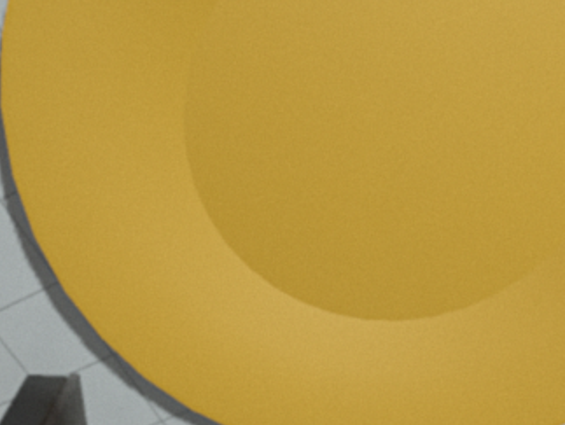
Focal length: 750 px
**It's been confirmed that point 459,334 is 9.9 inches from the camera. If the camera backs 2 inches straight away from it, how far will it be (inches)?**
11.9 inches

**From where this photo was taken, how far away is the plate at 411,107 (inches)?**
About 8.9 inches

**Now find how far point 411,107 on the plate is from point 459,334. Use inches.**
About 3.1 inches

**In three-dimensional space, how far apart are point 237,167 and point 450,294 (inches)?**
About 3.3 inches

